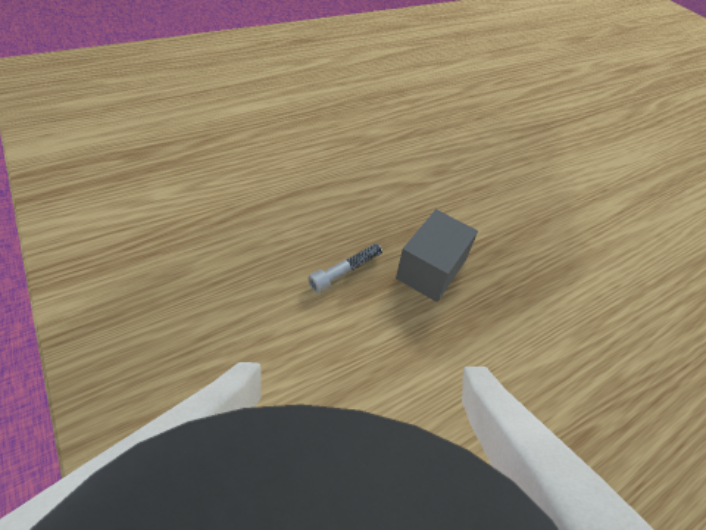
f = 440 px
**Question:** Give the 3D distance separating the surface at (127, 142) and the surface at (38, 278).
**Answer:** 0.122 meters

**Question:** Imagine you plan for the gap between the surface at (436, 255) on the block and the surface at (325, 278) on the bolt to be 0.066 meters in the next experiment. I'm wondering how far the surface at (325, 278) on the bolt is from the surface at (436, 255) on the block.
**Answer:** 0.063 meters

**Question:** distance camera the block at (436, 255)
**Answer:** 0.242 meters

